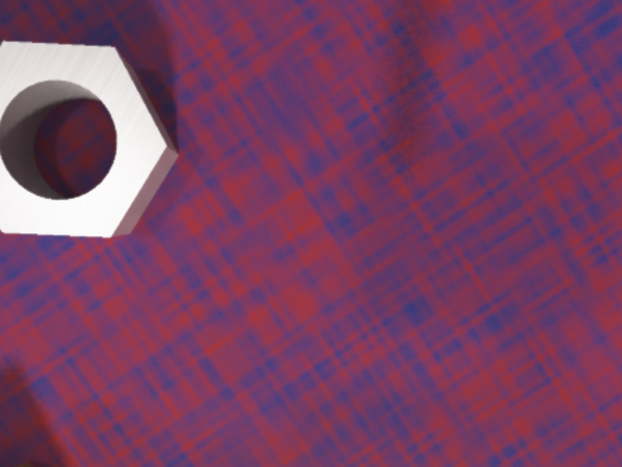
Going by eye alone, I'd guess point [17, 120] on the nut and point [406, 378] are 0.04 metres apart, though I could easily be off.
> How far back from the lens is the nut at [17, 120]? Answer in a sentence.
The range from the camera to the nut at [17, 120] is 0.13 metres.
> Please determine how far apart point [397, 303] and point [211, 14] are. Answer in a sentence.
Measured in 3D, the distance from point [397, 303] to point [211, 14] is 0.08 metres.
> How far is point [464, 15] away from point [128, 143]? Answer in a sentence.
A straight line from point [464, 15] to point [128, 143] would be 0.09 metres long.
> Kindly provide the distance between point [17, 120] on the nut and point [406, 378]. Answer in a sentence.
Measured point to point, point [17, 120] on the nut and point [406, 378] are 0.11 metres apart.
